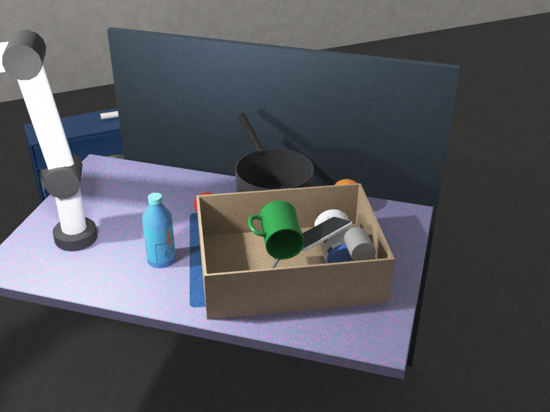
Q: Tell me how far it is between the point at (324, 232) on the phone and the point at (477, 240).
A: Approximately 5.6 ft
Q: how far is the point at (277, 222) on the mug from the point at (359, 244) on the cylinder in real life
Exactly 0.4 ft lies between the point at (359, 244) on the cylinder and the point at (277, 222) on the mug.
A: 0.4 ft
